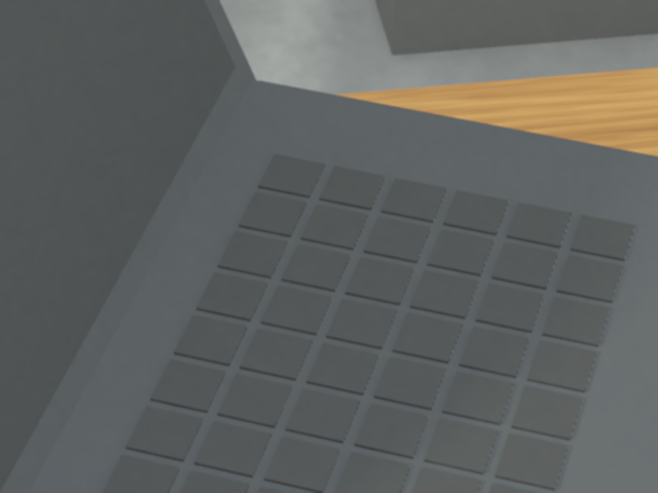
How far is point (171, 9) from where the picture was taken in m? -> 0.69
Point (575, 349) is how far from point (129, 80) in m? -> 0.149
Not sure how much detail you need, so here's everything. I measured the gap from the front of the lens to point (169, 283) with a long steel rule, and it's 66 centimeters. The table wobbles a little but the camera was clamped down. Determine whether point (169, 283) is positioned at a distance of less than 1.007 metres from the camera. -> Yes
